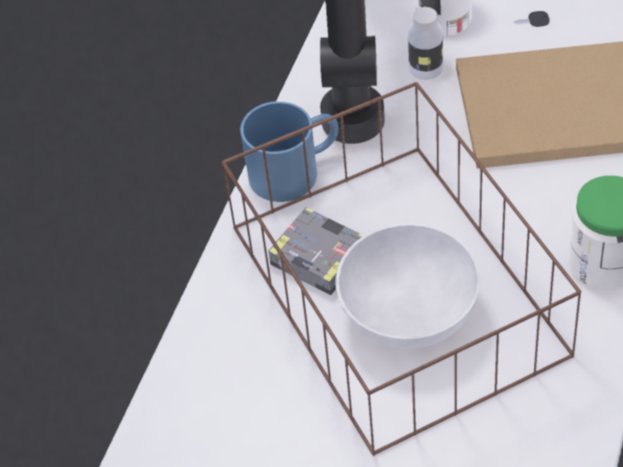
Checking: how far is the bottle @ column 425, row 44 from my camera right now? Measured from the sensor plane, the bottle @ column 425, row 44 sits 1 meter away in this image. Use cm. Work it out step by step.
Depth = 100.0 cm (as stated)
So the depth is 100.0 cm.
